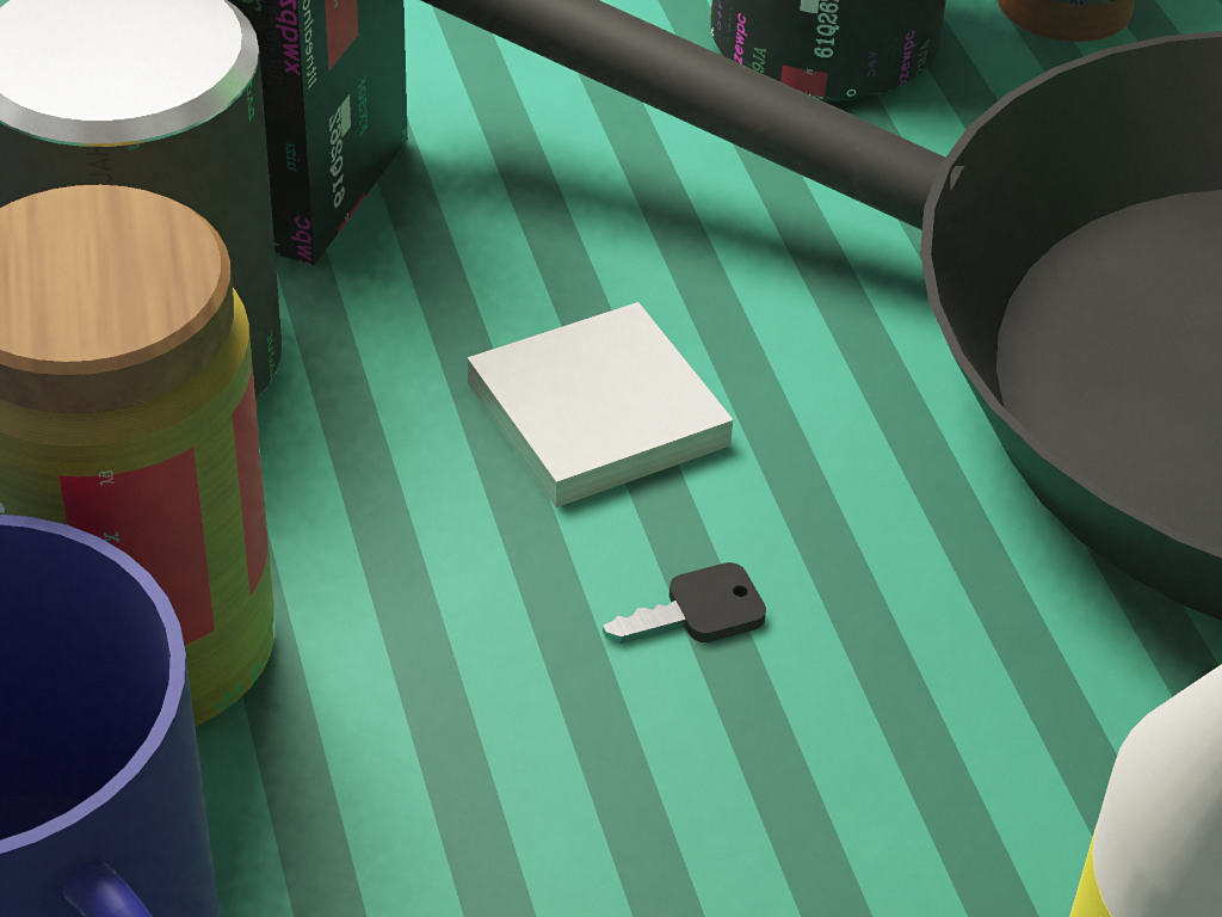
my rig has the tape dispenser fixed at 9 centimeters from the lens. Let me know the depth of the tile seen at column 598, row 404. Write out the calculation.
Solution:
True span ≈ 5.6 cm
Edges: (505, 434), (691, 369)
Span in pixels = √((691 − 505)² + (434 − 369)²) = 197 px
Focal length ≈ 2450 px
Depth = focal length × true span / span in pixels = 2450 × 5.6 / 197 = 69.6 cm
